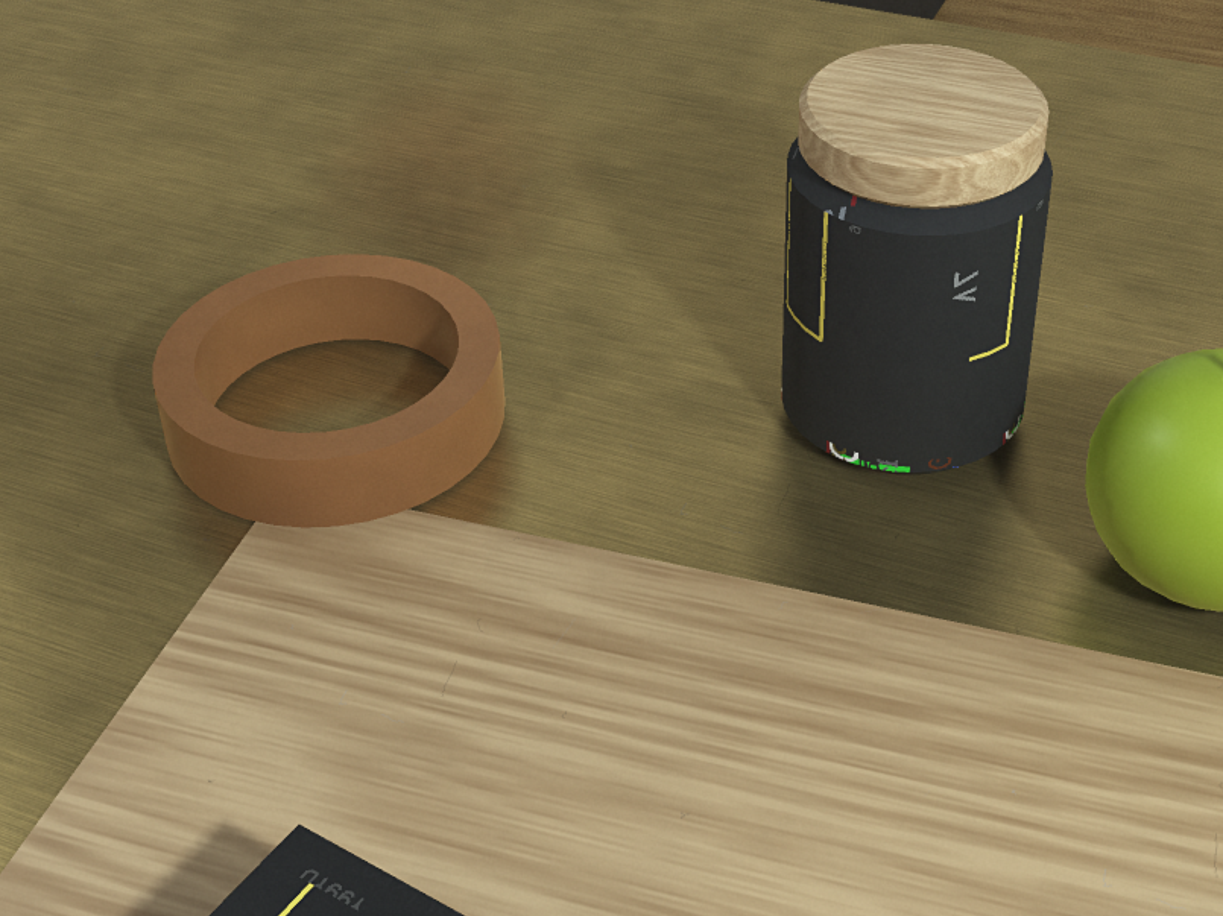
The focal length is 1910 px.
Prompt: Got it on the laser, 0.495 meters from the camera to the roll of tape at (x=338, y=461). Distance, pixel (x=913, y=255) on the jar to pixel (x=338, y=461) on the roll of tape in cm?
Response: 15.6cm

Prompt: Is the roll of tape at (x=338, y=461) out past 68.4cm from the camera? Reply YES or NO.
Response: NO

